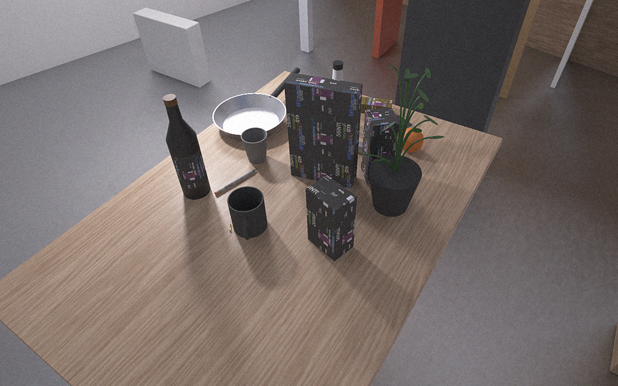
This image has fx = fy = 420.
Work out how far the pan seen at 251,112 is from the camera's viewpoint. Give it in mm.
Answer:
1455
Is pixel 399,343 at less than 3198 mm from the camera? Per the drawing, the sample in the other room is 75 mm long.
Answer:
Yes
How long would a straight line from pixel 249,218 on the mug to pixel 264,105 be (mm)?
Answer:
583
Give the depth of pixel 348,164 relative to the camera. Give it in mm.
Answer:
1122
